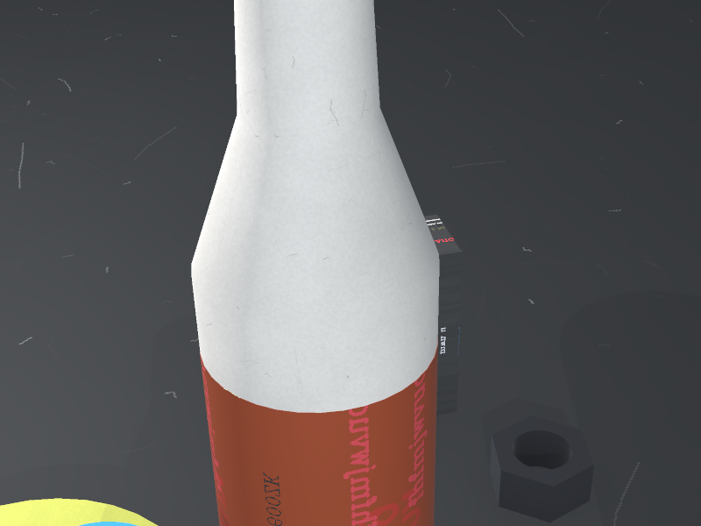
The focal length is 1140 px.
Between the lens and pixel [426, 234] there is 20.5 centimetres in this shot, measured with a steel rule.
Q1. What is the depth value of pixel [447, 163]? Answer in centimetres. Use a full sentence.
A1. The camera is separated from pixel [447, 163] by 47.6 centimetres.

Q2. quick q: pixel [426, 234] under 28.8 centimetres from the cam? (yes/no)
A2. yes

